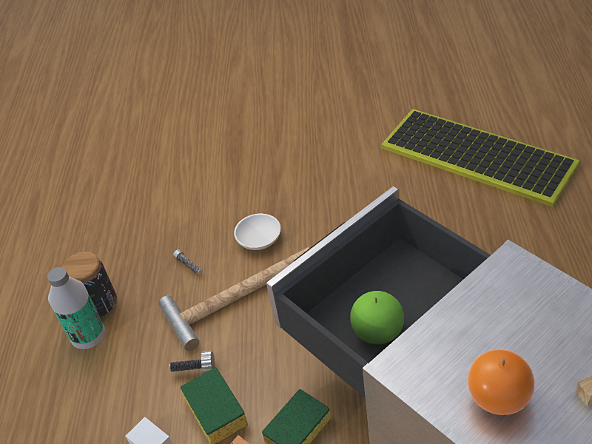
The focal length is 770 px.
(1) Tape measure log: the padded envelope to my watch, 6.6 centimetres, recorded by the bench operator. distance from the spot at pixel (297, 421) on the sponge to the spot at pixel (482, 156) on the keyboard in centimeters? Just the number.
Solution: 66
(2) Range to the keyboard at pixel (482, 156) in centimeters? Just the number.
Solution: 148.2
